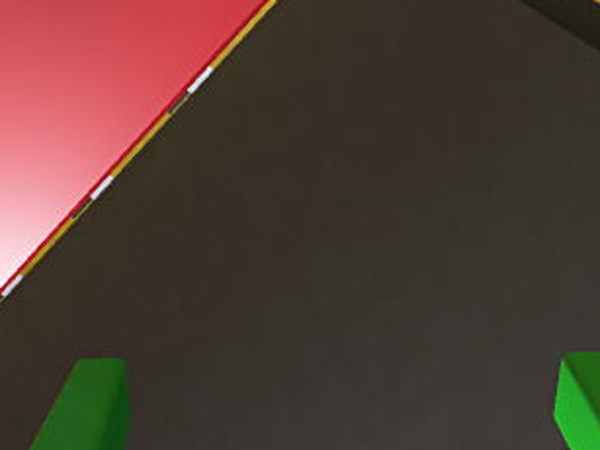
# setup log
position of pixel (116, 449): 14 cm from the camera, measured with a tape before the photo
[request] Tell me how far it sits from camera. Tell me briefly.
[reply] In camera coordinates, pixel (116, 449) has a depth of 14 cm.
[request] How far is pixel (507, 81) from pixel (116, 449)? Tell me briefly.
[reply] Going straight from pixel (507, 81) to pixel (116, 449) covers 44 cm.
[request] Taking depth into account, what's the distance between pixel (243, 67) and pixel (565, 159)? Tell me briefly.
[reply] A string stretched from pixel (243, 67) to pixel (565, 159) would measure 71.1 cm.
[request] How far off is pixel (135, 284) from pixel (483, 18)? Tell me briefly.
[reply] Pixel (483, 18) and pixel (135, 284) are 48 cm apart.
